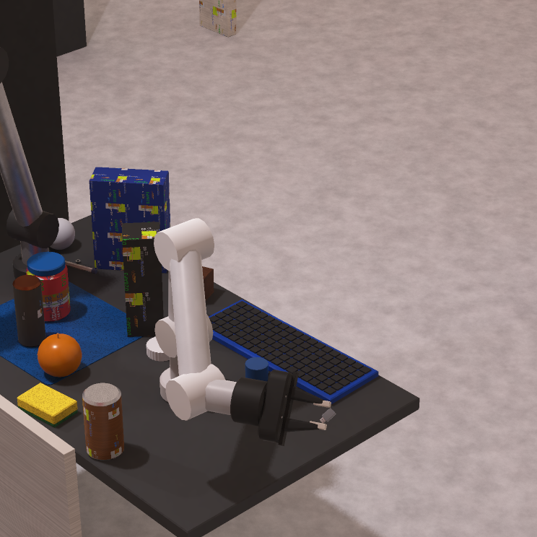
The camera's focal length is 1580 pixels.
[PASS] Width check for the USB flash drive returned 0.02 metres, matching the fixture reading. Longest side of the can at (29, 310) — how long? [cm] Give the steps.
Depth ≈ 297.3 cm
Edge pixels: (26, 275), (32, 346)
Span in pixels = √((32 − 26)² + (346 − 275)²) = 71 px
True span = depth × span in pixels / focal length = 297.3 × 71 / 1580 = 13.4 cm
